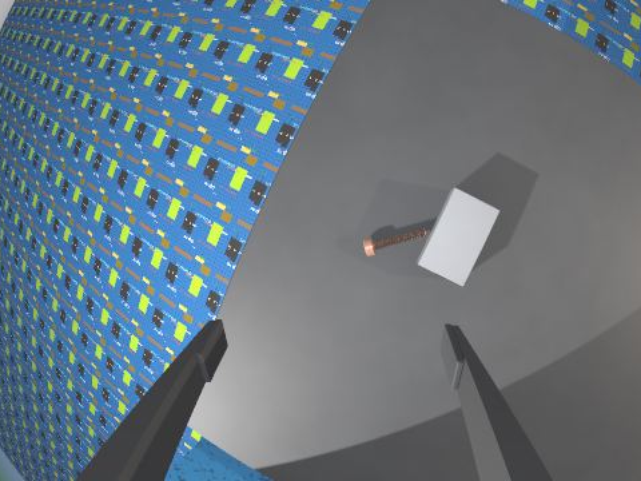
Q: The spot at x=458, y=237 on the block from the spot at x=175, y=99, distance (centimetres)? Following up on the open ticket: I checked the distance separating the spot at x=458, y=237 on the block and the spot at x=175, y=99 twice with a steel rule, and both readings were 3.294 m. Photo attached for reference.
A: 329.4 centimeters
